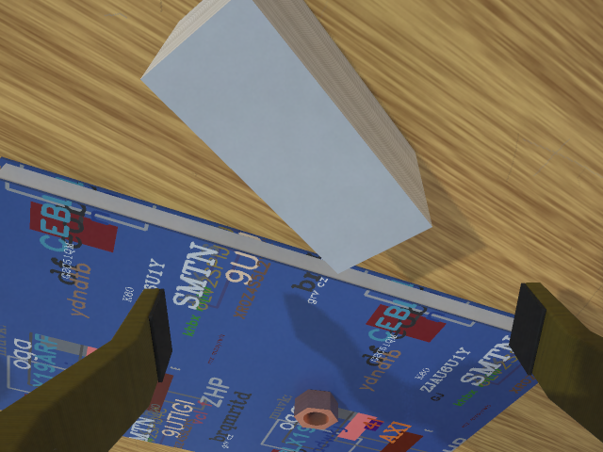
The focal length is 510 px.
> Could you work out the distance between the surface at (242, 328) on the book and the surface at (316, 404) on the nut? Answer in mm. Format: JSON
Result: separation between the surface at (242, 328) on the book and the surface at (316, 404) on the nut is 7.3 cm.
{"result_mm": 73}
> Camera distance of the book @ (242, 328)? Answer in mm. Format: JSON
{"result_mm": 283}
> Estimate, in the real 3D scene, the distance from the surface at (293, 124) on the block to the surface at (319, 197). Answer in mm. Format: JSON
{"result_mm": 30}
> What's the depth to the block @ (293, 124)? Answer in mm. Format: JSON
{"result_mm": 160}
